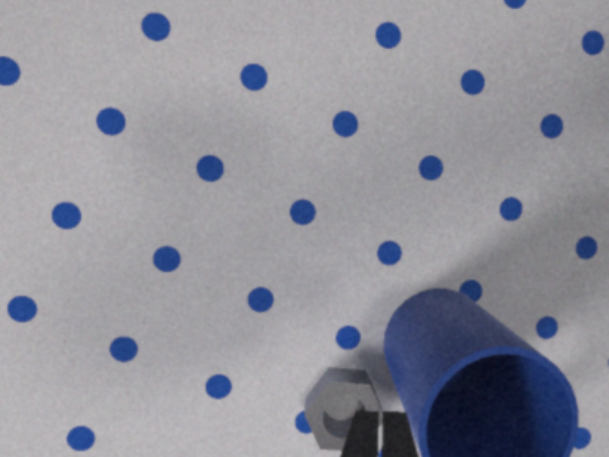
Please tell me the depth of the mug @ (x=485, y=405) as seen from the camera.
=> Approximately 0.243 meters
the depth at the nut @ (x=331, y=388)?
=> Approximately 0.261 meters
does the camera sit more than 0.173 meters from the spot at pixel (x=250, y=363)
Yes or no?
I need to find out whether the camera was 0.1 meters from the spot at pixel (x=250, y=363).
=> Yes
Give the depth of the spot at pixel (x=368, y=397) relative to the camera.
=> Approximately 0.261 meters
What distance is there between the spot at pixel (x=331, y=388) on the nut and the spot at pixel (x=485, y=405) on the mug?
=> Approximately 0.083 meters
